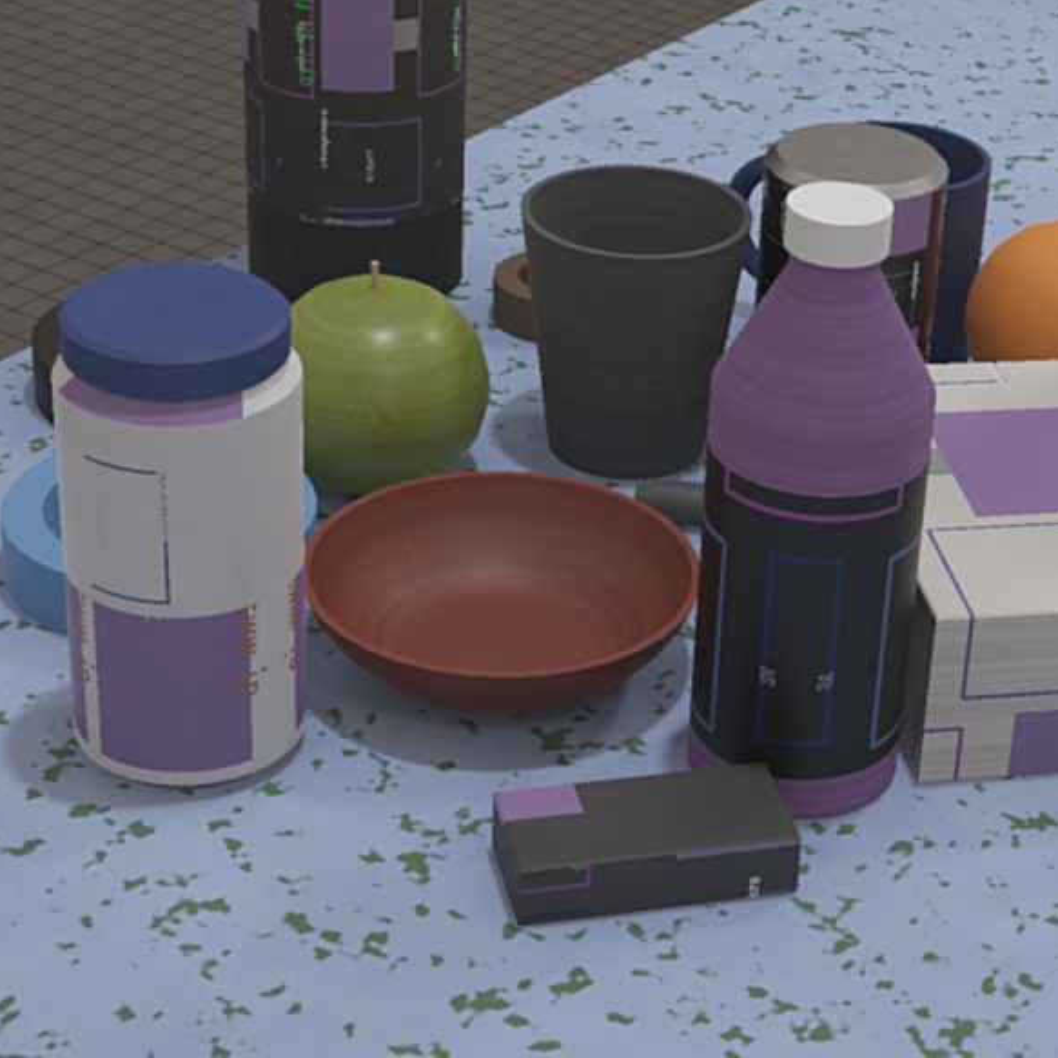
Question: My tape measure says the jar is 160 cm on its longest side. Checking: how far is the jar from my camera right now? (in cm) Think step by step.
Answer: 160 cm can't be right, so I'll go by the picture.
Physical size ≈ 15.5 cm
Edge pixels: (169, 264), (202, 787)
Size in pixels = √((202 - 169)² + (787 - 264)²) = 524 px
Focal length ≈ 2770 px
Depth = focal length × physical size / size in pixels = 2770 × 15.5 / 524 = 81.9 cm
